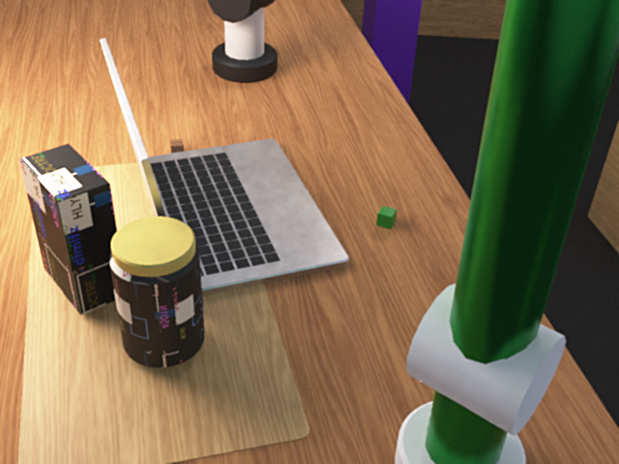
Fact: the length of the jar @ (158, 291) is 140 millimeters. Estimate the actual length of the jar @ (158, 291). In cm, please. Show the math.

Actual size ≈ 14.0 cm (given)
So the length is 14.0 cm.
